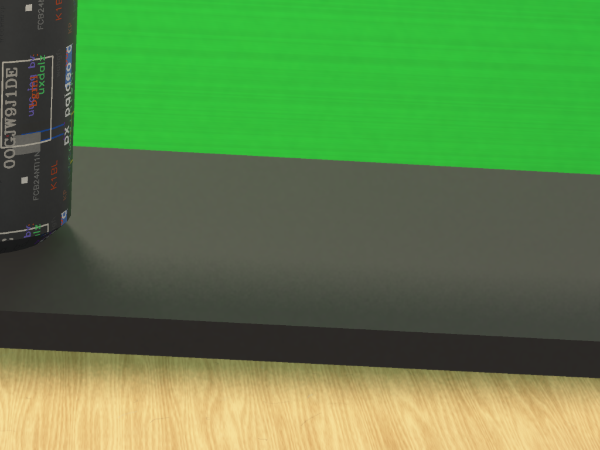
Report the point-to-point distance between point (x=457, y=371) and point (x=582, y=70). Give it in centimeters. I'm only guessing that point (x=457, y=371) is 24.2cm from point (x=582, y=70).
Approx. 21.2cm.
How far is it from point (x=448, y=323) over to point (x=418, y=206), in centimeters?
Approx. 11.9cm.
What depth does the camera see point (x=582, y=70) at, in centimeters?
Approx. 135.2cm.
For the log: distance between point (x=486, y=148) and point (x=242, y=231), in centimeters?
Approx. 70.2cm.
